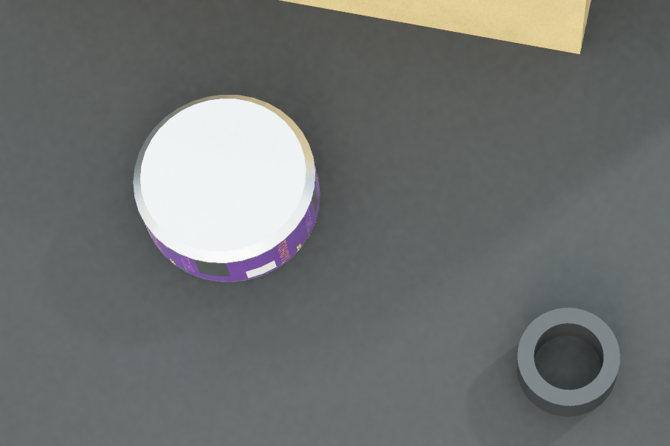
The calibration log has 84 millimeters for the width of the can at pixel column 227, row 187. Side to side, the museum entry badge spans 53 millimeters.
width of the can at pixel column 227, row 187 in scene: 84 millimeters
